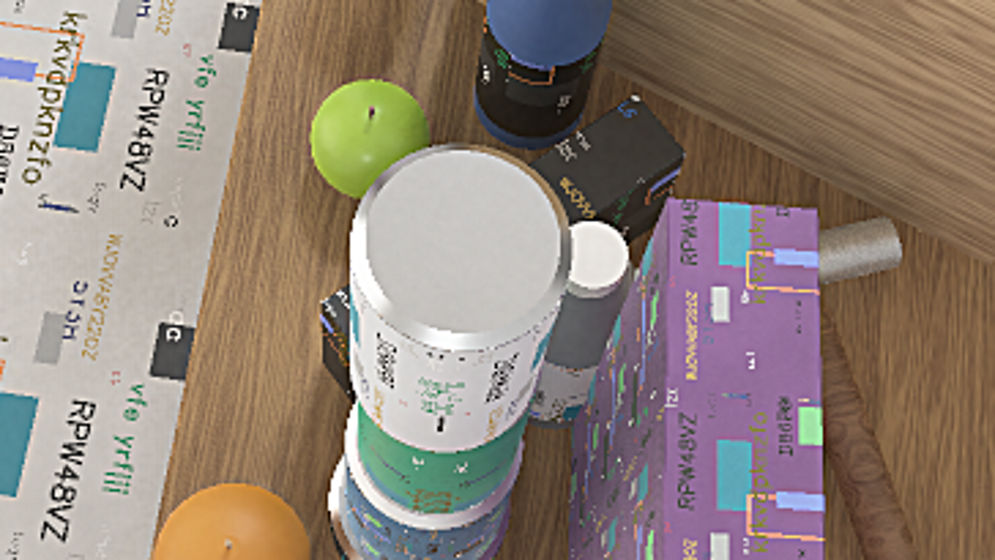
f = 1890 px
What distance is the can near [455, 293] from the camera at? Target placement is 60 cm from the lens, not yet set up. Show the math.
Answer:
Real size ≈ 6.2 cm
Opposite edges: (351, 299), (561, 299)
Size in the image = 561 − 351 = 210 px
Depth = focal length × real size ÷ size in the image = 1890 × 6.2 ÷ 210 = 55.8 cm
